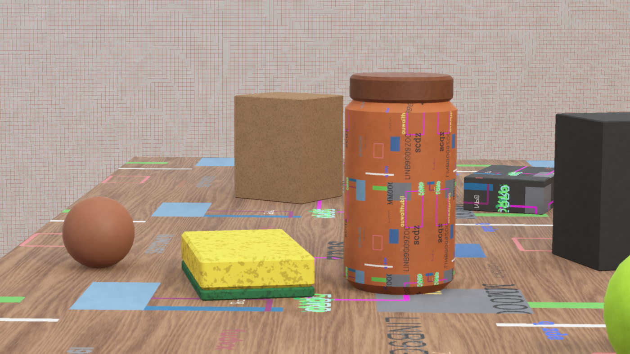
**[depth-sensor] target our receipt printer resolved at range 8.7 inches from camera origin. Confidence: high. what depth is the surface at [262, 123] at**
48.9 inches.

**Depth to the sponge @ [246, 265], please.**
33 inches.

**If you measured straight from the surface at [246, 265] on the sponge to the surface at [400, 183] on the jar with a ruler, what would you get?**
3.9 inches.

